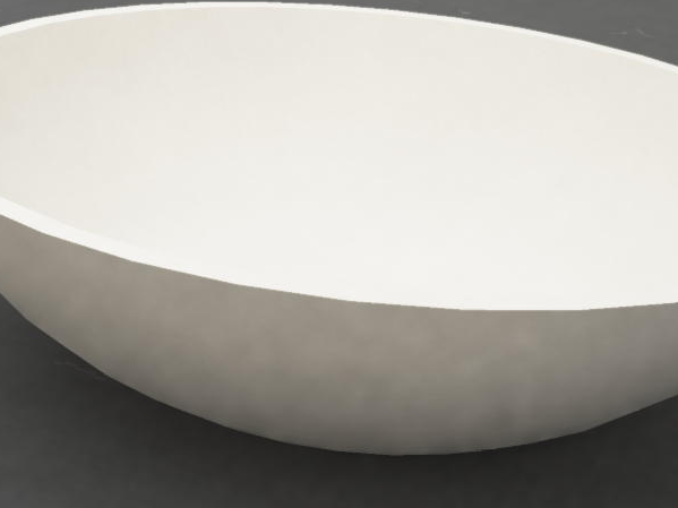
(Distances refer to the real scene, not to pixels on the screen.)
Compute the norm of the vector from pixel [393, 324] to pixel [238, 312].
Roughly 1.4cm.
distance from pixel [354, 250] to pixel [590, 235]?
Roughly 3.3cm.
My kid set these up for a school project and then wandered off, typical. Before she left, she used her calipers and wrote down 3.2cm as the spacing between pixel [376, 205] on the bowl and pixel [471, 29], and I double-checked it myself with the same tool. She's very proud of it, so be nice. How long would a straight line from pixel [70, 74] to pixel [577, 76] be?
Roughly 7.5cm.
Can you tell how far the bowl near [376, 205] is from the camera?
Roughly 23.4cm.
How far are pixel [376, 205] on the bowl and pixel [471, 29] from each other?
3.2cm.
